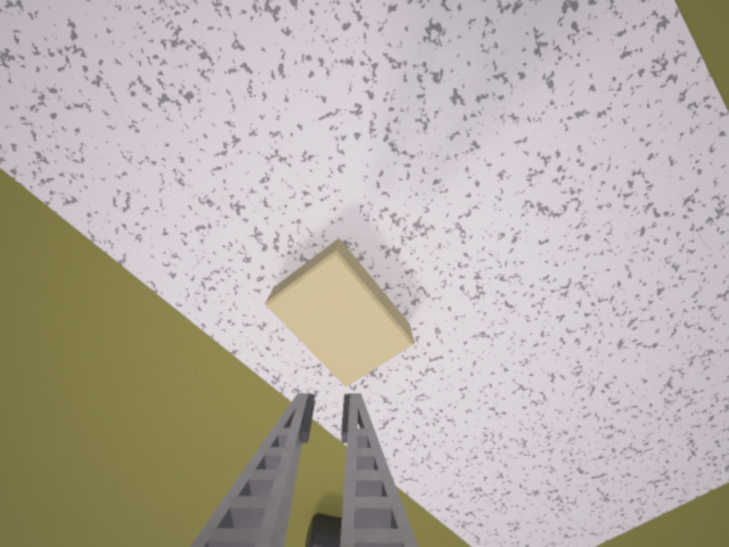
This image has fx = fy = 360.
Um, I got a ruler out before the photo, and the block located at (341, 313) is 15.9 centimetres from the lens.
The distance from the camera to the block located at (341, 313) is 15.9 centimetres.
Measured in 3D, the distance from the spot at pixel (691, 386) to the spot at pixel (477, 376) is 12.1 centimetres.
